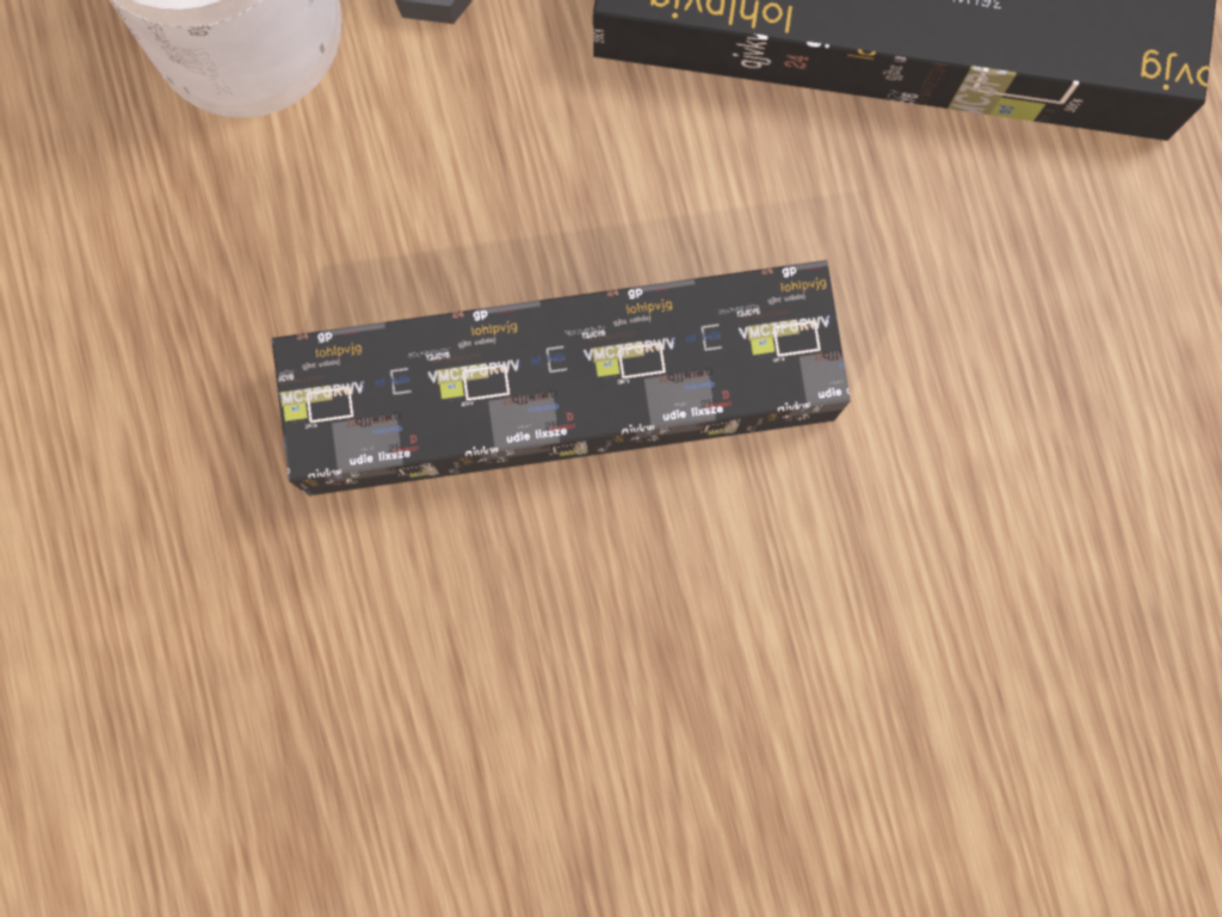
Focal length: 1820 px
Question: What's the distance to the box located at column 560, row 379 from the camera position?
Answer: 58.2 centimetres

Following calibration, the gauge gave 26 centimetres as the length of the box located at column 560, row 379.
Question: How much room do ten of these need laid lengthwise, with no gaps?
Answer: 260 centimetres

